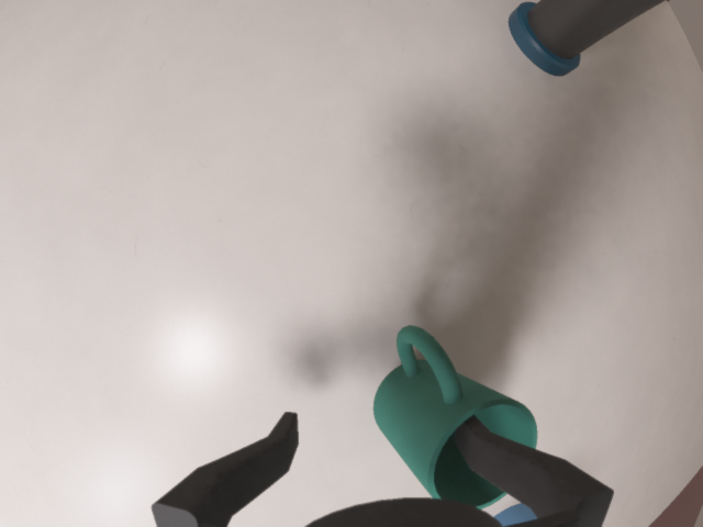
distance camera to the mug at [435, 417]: 152mm.
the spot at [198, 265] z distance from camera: 206mm.
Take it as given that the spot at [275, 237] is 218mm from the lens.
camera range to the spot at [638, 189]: 306mm.
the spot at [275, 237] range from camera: 218mm.
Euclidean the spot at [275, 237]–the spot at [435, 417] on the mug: 143mm.
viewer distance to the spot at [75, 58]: 186mm.
